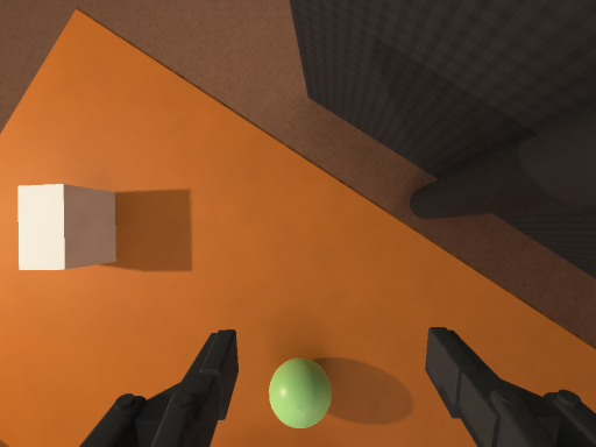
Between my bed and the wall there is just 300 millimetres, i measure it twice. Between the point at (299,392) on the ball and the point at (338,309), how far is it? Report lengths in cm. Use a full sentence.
The segment joining the point at (299,392) on the ball and the point at (338,309) has a length of 6 centimetres.

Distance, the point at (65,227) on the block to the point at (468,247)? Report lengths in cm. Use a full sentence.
The segment joining the point at (65,227) on the block and the point at (468,247) has a length of 90.8 centimetres.

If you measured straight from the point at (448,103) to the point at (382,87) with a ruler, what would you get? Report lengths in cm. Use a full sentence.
A straight line from the point at (448,103) to the point at (382,87) would be 13.7 centimetres long.

